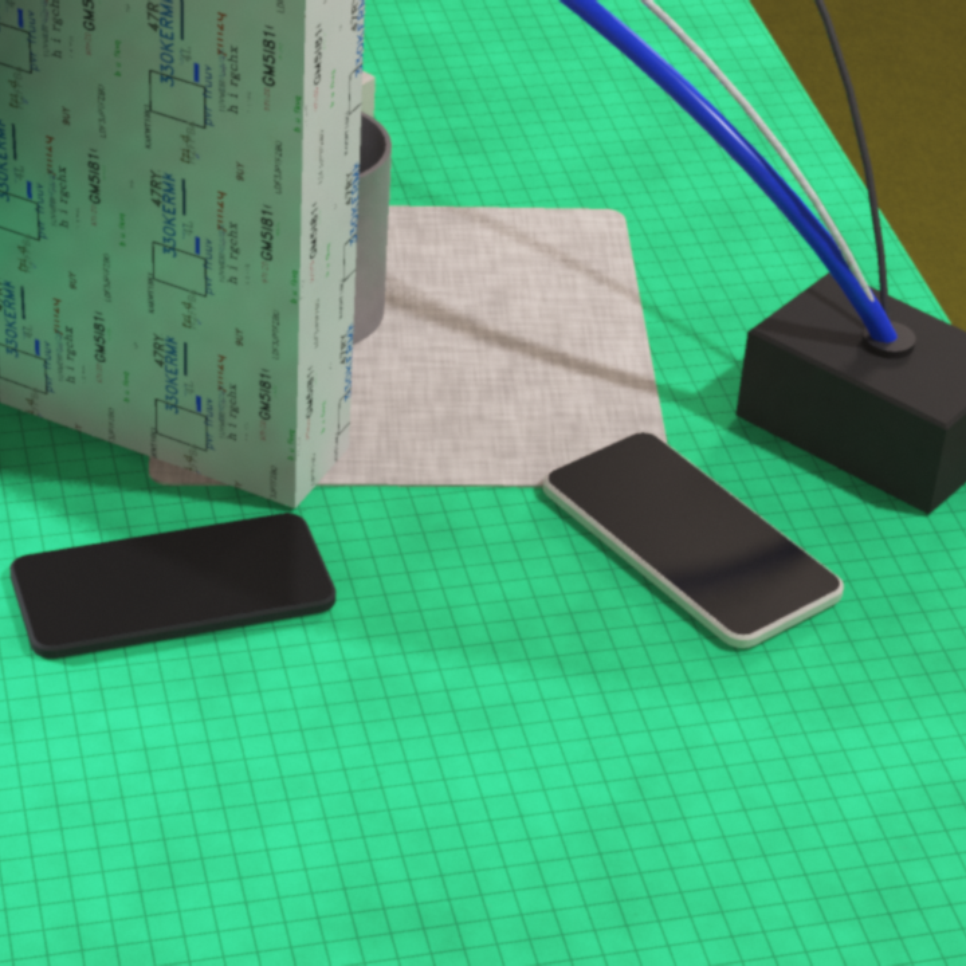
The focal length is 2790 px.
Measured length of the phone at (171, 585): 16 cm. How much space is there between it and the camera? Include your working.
Physical span = 16.0 cm (as stated)
Edge pixels: (20, 609), (323, 559)
Apparent span = sqrt((323 - 20)^2 + (609 - 559)^2) = 307 px
Depth = focal length * physical span / apparent span = 2790 * 16.0 / 307 = 145.4 cm
